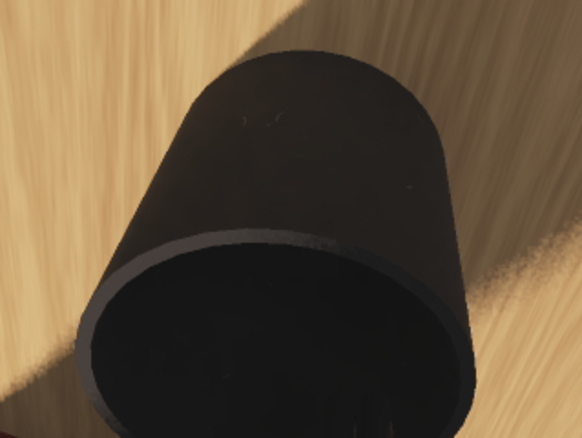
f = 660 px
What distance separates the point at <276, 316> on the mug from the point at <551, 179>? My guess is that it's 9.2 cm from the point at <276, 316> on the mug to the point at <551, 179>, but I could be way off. 9 cm.
